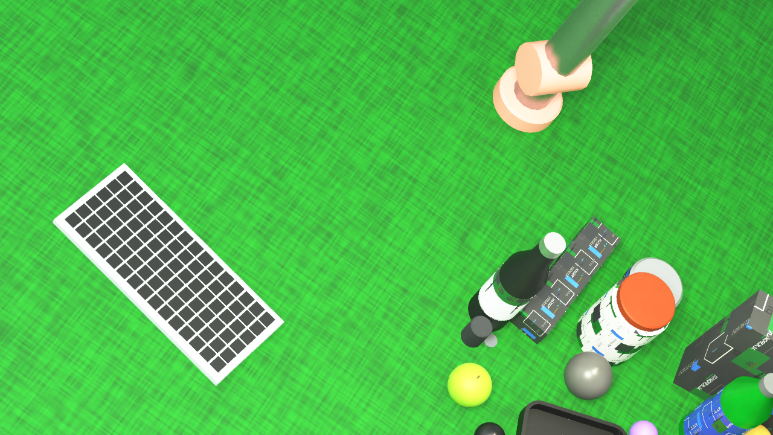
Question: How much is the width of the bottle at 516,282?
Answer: 0.06 m

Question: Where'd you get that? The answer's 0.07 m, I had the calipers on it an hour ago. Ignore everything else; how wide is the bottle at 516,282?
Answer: 0.07 m

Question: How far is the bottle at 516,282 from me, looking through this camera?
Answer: 2.81 m

